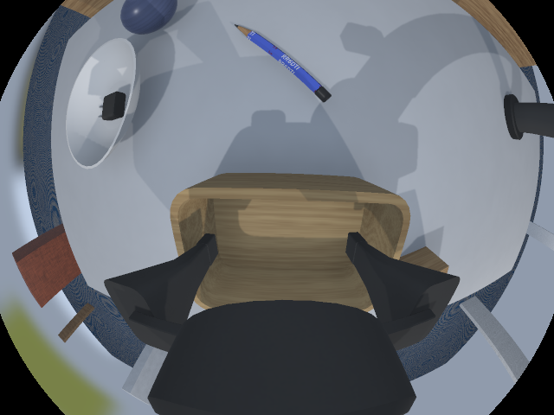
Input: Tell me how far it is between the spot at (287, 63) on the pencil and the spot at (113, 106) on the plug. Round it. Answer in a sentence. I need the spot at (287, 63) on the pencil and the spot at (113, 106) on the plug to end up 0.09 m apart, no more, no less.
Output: That's roughly 0.19 m.
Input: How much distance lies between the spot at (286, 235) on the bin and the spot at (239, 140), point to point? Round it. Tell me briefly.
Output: Around 0.1 m, point to point.
